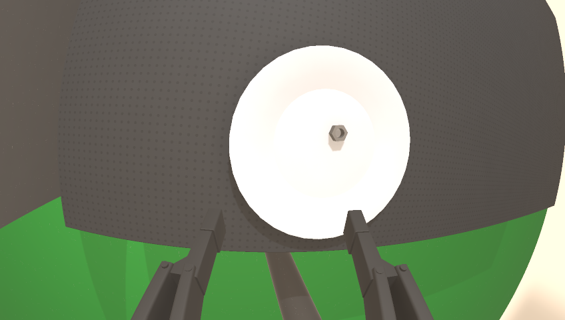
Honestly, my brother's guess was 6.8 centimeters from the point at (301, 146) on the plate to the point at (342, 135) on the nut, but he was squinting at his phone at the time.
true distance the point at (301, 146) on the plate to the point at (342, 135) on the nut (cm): 5.4
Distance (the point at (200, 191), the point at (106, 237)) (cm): 97.7
